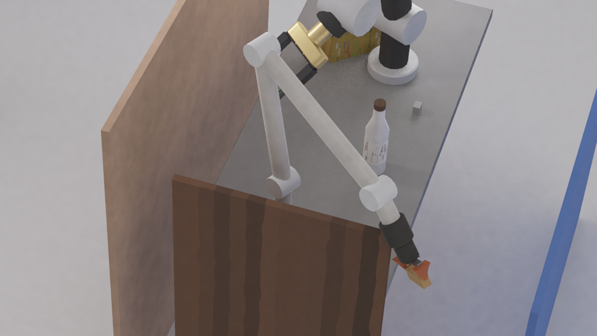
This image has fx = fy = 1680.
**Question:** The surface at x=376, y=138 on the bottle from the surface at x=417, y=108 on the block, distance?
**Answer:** Around 28 centimeters.

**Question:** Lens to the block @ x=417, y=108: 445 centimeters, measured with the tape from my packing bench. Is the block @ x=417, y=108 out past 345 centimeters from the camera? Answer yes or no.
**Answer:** Yes.

